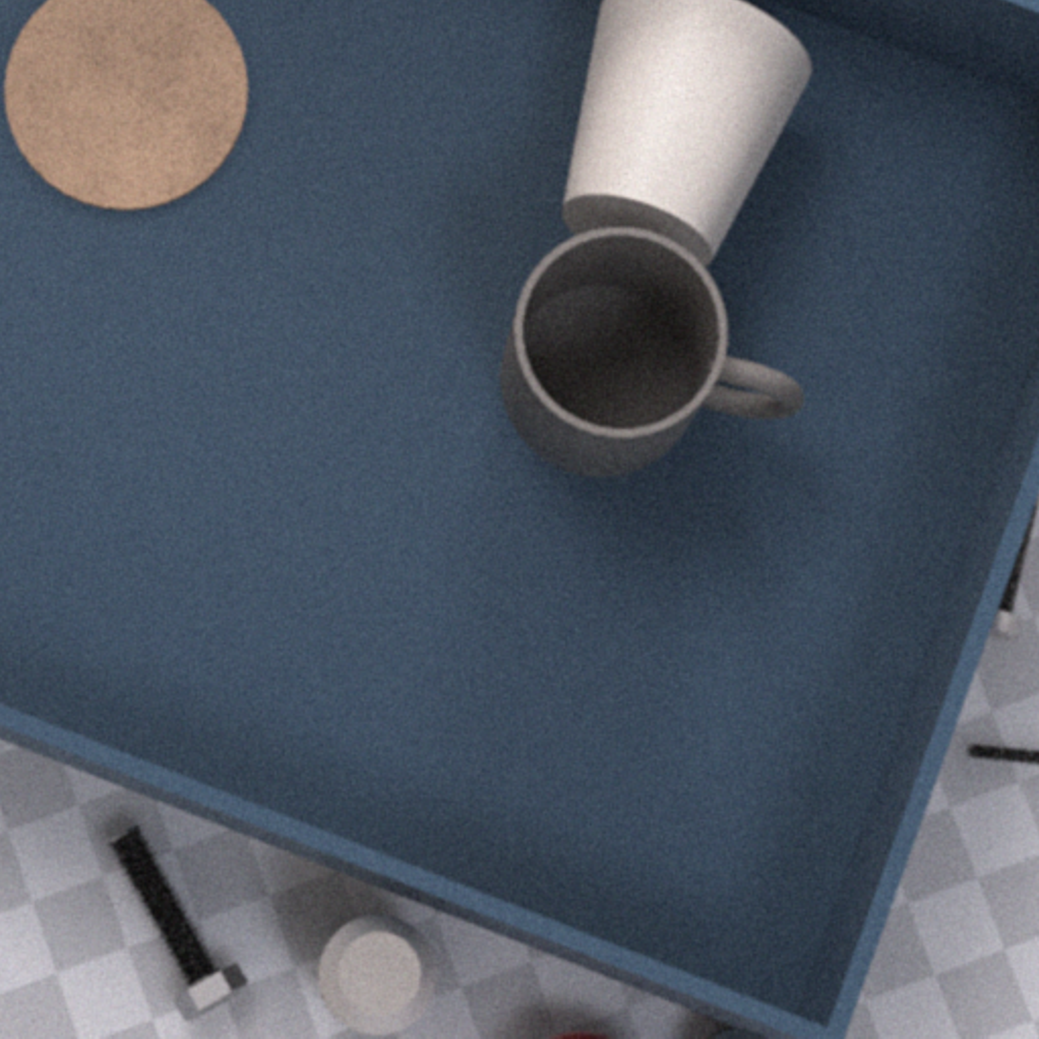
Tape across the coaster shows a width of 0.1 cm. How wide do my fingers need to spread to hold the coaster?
It looks closer to 0.1 m, so I'd double-check that 0.1 cm.
